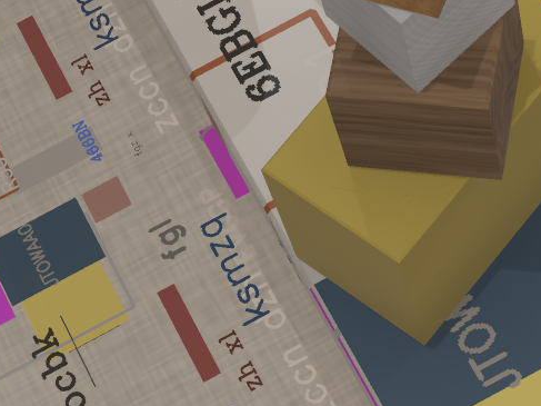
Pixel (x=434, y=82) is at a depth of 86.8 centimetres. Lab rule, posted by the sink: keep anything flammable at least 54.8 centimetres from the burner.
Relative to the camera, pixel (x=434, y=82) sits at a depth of 86.8 centimetres.
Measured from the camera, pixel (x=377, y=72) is 87.5 centimetres away.
